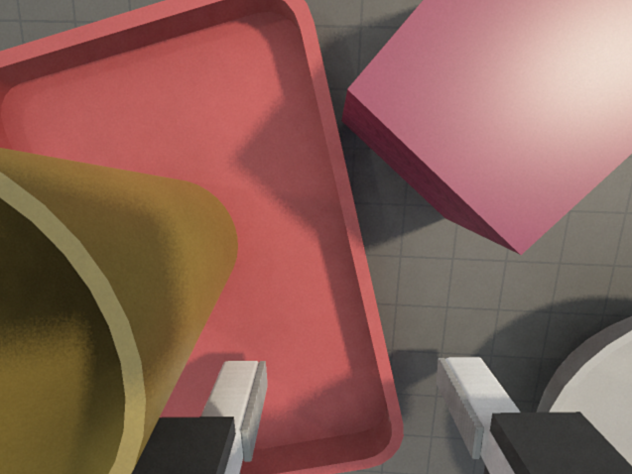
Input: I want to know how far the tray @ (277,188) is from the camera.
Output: 5.2 in
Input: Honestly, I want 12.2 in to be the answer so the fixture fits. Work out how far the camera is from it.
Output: 5.2 in
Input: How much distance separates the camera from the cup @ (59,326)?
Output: 4.1 in
